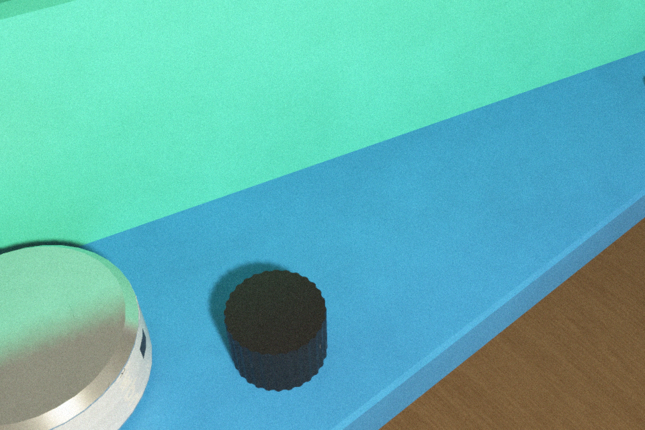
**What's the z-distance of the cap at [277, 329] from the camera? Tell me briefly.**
27.9 centimetres.

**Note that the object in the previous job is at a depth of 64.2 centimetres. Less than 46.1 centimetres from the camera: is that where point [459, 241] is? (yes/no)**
Yes

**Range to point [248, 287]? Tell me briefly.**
Around 29.2 centimetres.

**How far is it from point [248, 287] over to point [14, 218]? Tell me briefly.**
10.8 centimetres or so.

